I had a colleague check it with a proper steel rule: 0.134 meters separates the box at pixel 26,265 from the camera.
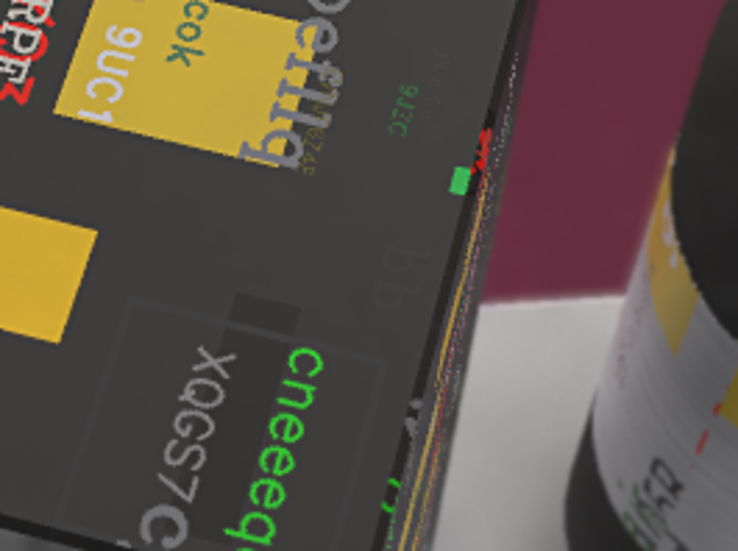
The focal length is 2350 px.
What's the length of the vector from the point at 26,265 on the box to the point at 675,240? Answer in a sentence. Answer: It comes to 0.1 meters.
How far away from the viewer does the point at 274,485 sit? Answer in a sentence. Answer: It's 0.129 meters away.
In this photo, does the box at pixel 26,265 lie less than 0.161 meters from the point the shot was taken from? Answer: Yes.
